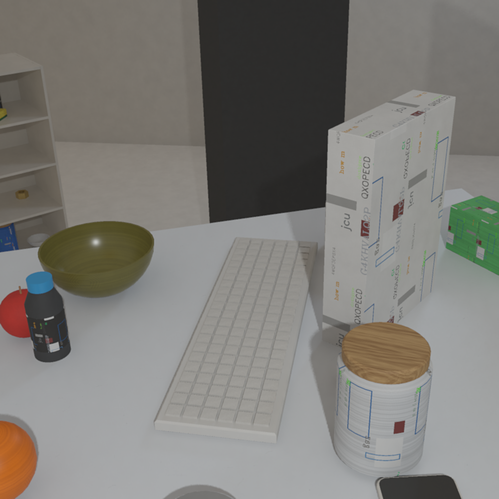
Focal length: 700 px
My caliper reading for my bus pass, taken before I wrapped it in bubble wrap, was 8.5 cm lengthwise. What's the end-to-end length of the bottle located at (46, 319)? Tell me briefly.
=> About 11.3 cm, I think.
